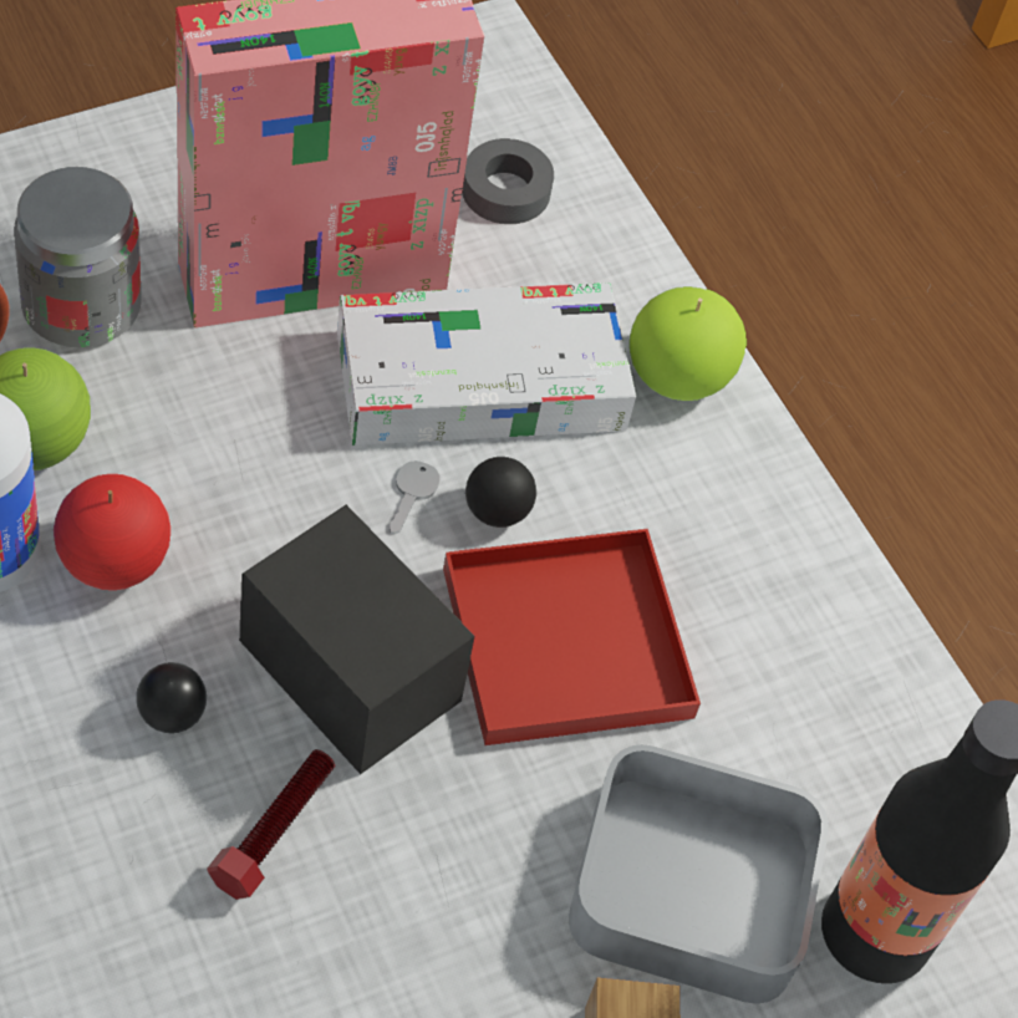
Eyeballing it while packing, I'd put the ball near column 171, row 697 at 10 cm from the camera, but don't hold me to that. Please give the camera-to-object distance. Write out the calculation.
True size ≈ 3.9 cm
Edges: (136, 697), (205, 697)
Size in the image = 205 − 136 = 69 px
Focal length ≈ 2200 px
Depth = focal length × true size / size in the image = 2200 × 3.9 / 69 = 124.3 cm
